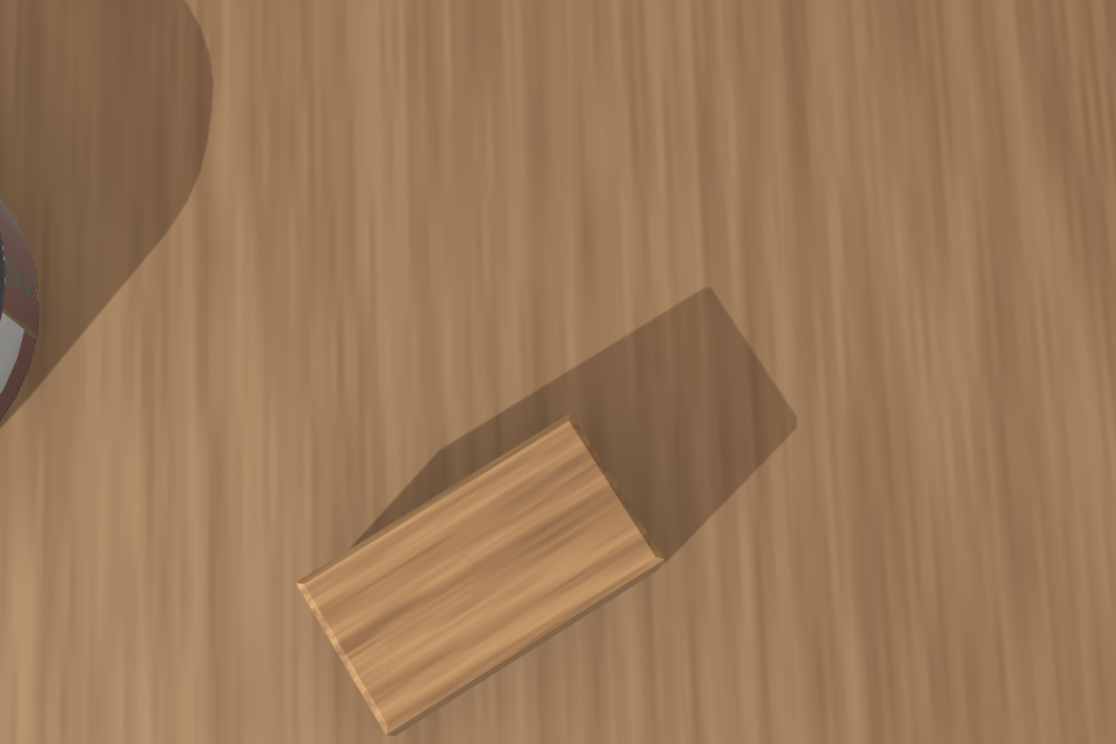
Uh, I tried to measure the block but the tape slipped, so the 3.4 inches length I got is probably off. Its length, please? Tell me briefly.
The overall length of the block works out to 2.7 inches.
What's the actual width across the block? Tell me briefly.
Width-wise, the block comes in at 1.5 inches.
